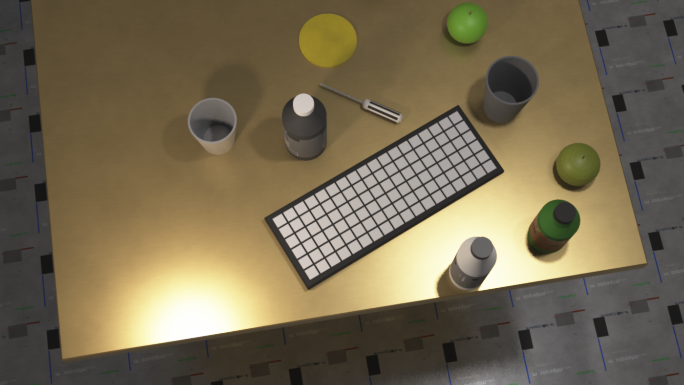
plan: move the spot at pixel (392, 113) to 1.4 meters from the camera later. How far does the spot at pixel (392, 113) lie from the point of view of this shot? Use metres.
The camera is 1.61 meters from the spot at pixel (392, 113).

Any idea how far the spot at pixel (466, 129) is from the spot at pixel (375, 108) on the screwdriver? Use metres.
Approximately 0.15 meters.

